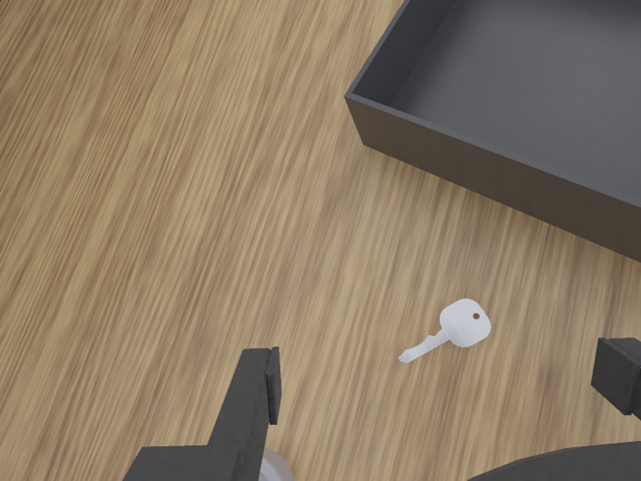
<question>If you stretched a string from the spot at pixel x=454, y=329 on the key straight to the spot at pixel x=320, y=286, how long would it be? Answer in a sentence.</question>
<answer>It's about 0.093 metres.</answer>
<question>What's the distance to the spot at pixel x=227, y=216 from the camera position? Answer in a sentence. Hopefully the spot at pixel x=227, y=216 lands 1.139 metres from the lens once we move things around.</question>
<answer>Its depth is about 0.314 metres.</answer>
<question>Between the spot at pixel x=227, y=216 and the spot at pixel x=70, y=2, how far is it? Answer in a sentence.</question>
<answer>They're about 0.379 metres apart.</answer>
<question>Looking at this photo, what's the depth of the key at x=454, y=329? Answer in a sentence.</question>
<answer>The camera is 0.237 metres from the key at x=454, y=329.</answer>
